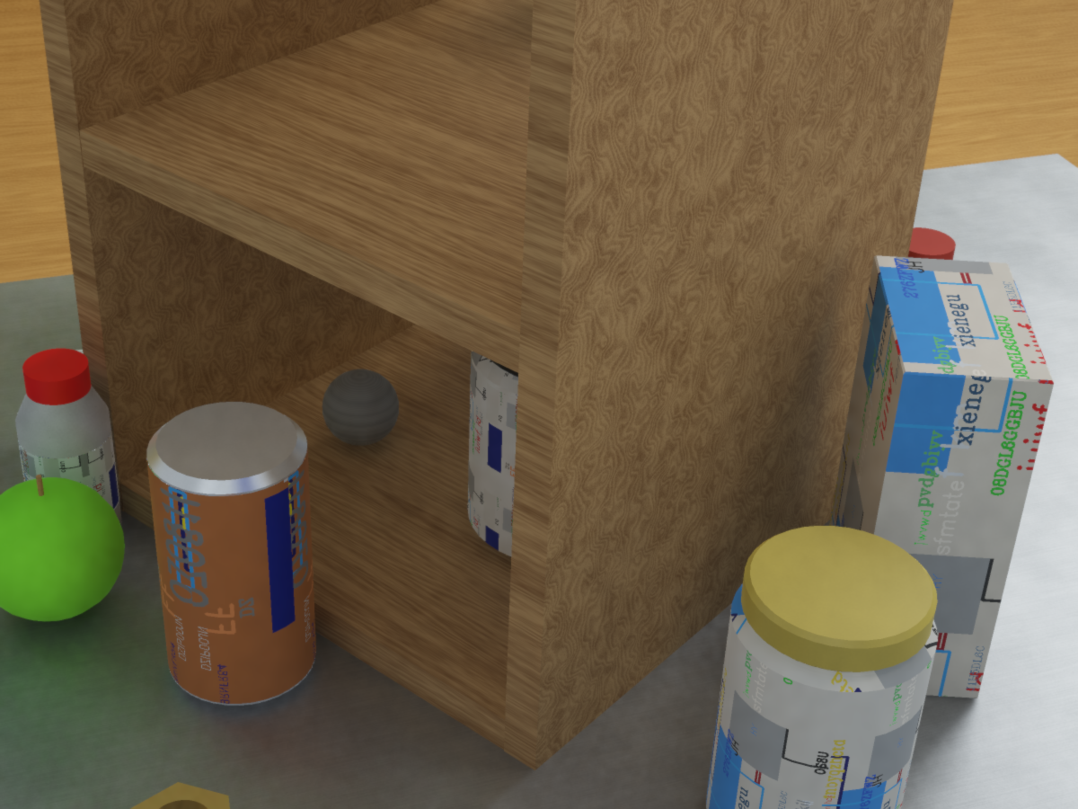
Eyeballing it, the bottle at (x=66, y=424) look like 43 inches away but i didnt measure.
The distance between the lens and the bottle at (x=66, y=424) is 31.4 inches.
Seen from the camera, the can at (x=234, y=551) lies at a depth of 27.4 inches.
